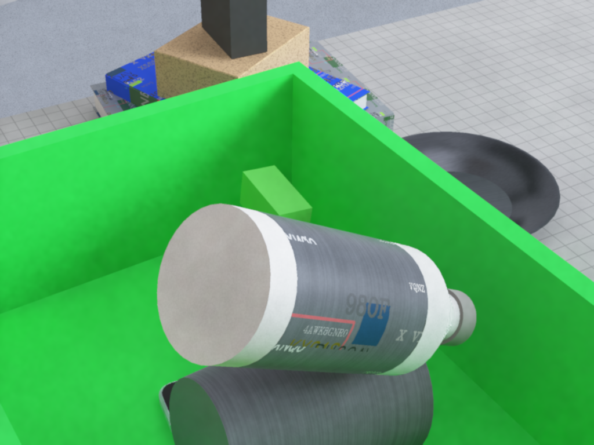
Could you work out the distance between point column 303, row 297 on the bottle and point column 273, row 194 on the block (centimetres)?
About 23.2 cm
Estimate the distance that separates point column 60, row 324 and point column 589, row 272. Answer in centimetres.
About 37.2 cm
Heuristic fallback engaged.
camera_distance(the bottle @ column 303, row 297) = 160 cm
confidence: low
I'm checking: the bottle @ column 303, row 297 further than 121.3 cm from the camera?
No
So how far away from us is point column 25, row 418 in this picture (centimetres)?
About 56.6 cm
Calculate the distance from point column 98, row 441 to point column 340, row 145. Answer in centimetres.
About 24.7 cm
